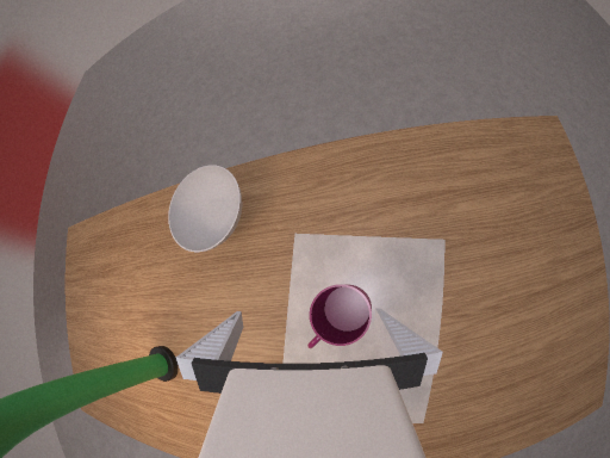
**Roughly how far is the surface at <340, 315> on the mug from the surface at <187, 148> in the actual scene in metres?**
Roughly 1.871 m.

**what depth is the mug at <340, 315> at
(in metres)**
Maybe 0.454 m.

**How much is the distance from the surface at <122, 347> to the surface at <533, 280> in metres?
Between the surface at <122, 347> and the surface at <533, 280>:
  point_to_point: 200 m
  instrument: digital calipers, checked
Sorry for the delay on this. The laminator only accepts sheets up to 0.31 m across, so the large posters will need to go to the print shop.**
About 1.019 m, going by the photo. Is 200 m a typo?

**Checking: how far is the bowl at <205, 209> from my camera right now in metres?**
0.576 m from the camera.

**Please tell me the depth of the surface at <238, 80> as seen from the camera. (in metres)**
Somewhere near 1.876 m.

